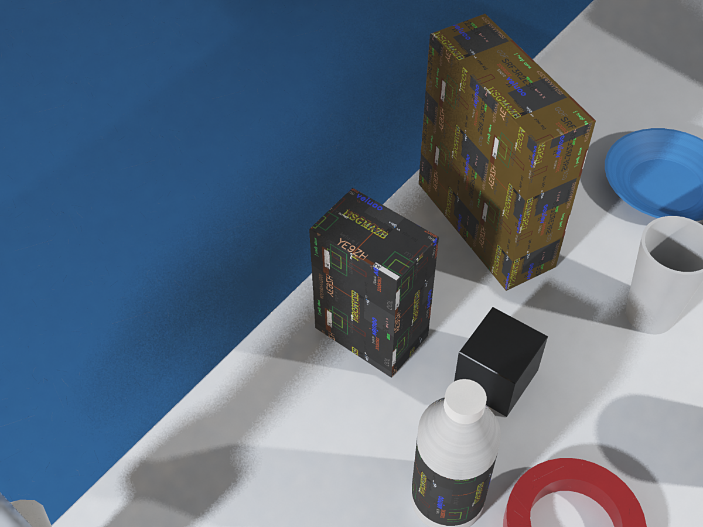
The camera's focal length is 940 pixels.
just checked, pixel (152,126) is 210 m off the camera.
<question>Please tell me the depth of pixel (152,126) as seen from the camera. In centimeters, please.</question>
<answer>Roughly 206.8 cm. The 210 m figure must have the wrong number or unit.</answer>
